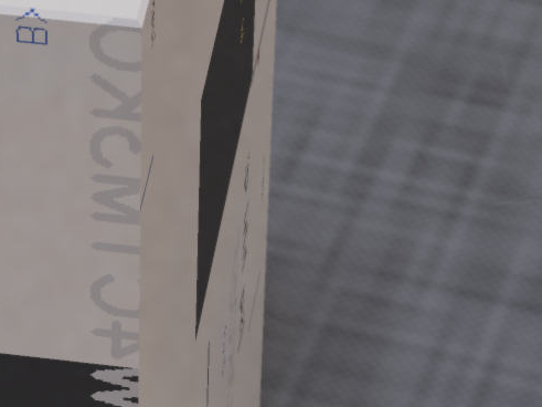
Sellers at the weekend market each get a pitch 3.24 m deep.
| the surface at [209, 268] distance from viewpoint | 0.54 m |
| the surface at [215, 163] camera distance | 0.53 m |
